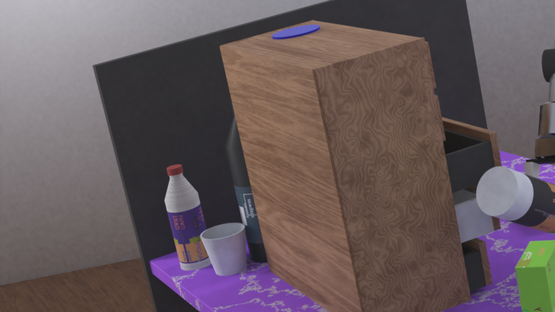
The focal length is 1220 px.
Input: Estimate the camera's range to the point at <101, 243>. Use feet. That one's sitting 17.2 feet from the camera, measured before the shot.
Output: 17.2 feet
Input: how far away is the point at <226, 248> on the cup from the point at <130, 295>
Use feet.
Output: 8.7 feet
